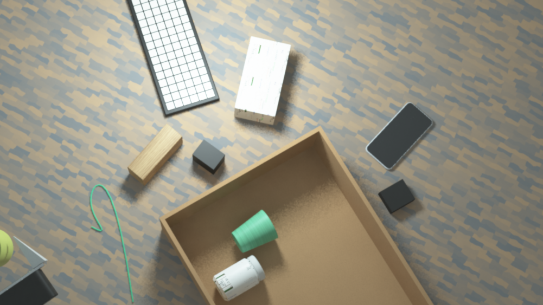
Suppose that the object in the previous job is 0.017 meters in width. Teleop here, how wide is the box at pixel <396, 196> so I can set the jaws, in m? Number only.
0.07
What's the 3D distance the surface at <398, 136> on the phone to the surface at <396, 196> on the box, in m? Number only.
0.15
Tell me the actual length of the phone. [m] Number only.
0.16
